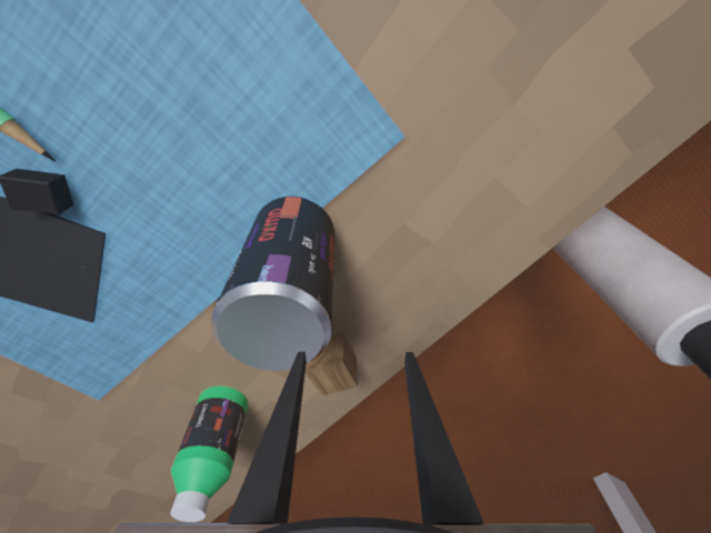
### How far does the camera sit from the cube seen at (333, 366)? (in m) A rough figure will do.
Approximately 0.34 meters

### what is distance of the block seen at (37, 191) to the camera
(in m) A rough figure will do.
Approximately 0.25 meters

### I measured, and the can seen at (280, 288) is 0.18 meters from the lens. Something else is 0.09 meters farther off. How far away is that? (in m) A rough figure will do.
0.27 meters

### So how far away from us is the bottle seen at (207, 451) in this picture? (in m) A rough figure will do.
Approximately 0.34 meters

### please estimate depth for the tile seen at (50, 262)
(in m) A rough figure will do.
Approximately 0.3 meters

